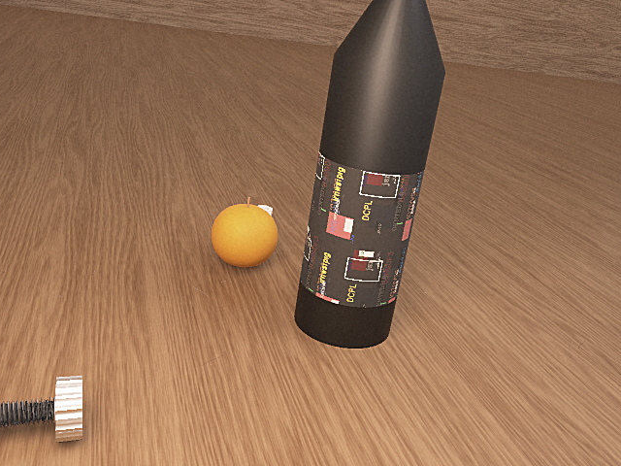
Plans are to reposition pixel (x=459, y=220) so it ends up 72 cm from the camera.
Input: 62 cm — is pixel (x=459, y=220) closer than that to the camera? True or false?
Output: False
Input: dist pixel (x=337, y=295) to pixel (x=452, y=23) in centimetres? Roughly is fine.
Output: ~342 cm
